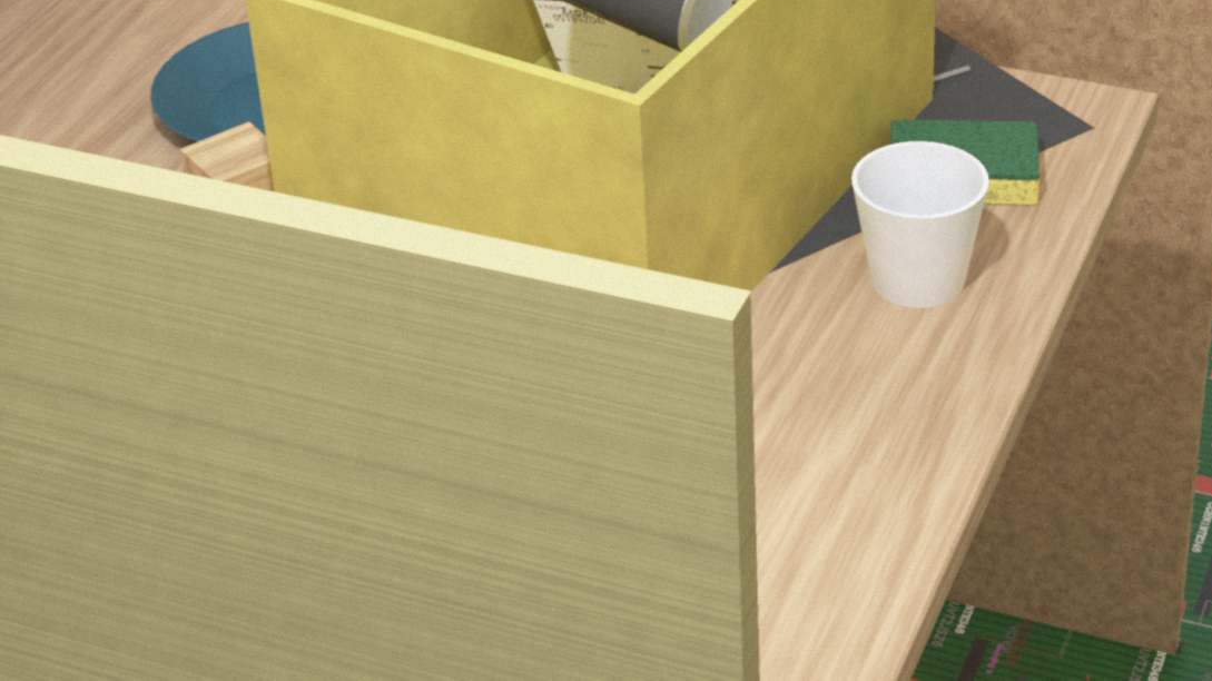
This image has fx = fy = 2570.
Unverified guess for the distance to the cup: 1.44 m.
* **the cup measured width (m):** 0.08
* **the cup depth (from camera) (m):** 1.67
